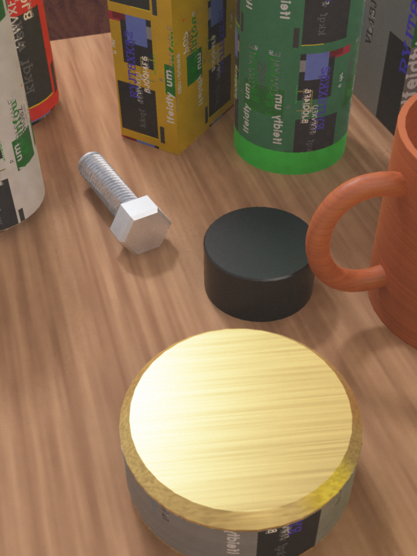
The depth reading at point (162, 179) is 41 centimeters.
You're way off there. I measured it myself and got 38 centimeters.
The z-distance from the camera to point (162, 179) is 38 centimeters.
